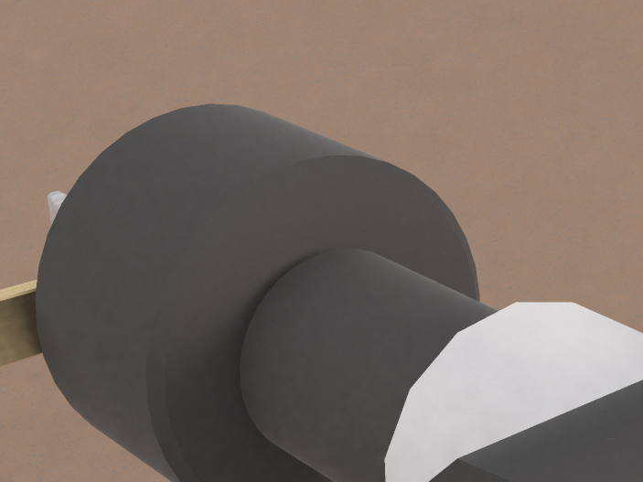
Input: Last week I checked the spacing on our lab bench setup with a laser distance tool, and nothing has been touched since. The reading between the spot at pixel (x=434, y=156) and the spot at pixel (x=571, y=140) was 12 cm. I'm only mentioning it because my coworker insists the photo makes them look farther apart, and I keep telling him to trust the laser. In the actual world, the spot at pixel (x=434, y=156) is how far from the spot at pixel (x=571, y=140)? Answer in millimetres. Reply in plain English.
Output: It comes to 120 mm.
